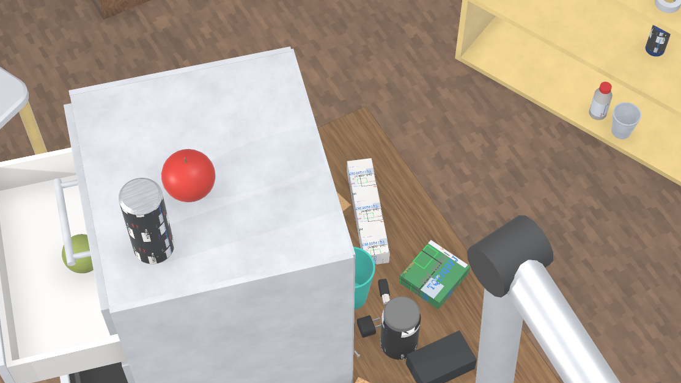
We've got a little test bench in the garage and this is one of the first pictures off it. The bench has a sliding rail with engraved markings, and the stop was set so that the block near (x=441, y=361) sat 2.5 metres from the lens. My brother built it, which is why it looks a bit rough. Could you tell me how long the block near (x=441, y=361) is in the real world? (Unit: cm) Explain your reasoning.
Depth ≈ 250.0 cm (your figure)
Edge pixels: (412, 374), (470, 347)
Span in pixels = √((470 − 412)² + (374 − 347)²) = 64 px
Focal length ≈ 1240 px
Physical span = depth × span in pixels / focal length = 250.0 × 64 / 1240 = 12.9 cm
